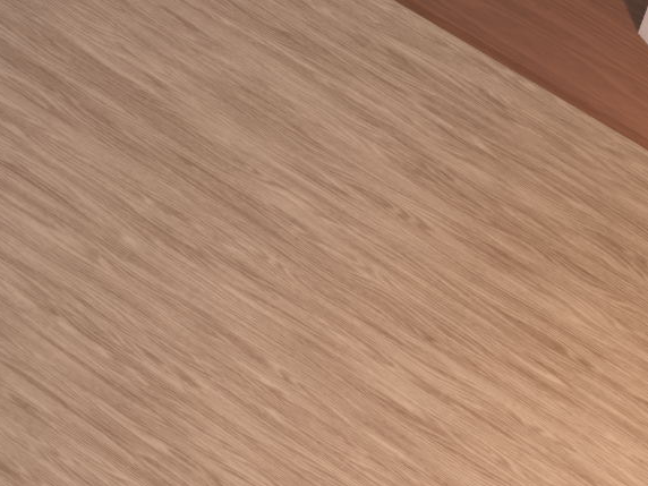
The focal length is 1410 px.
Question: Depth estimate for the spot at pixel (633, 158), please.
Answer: 2.67 metres

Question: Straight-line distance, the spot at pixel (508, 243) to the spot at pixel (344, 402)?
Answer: 0.43 metres

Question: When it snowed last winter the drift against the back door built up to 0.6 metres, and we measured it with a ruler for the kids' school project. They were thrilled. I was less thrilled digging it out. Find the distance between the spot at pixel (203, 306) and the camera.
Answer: 2.57 metres

